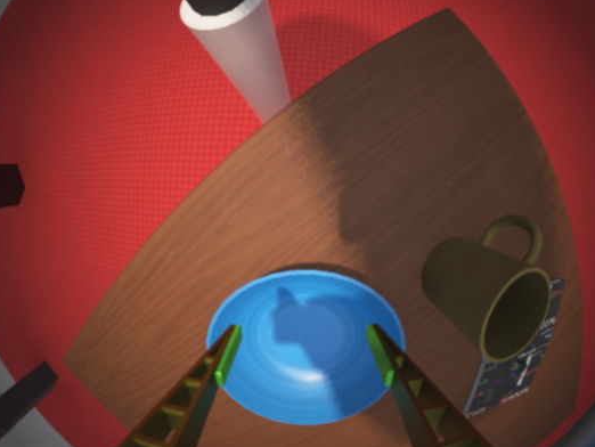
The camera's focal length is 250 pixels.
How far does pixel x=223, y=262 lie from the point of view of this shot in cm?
~23.1 cm
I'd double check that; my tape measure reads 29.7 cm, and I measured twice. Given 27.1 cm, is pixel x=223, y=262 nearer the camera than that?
no
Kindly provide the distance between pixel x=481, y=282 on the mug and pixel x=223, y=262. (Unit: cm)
~27.7 cm
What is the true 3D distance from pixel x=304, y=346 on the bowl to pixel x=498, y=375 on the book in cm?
~36.4 cm
